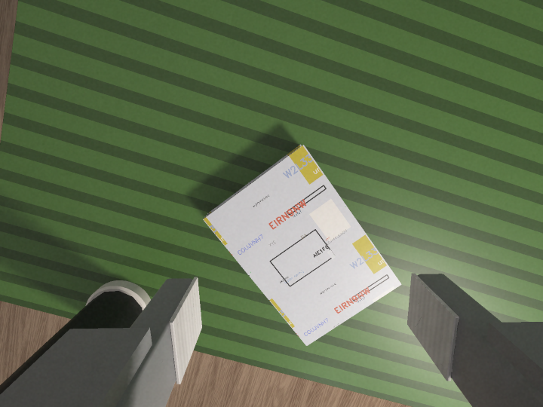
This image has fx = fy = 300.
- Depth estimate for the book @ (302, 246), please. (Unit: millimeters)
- Close to 389 mm.
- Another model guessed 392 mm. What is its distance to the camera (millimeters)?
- Roughly 389 mm.
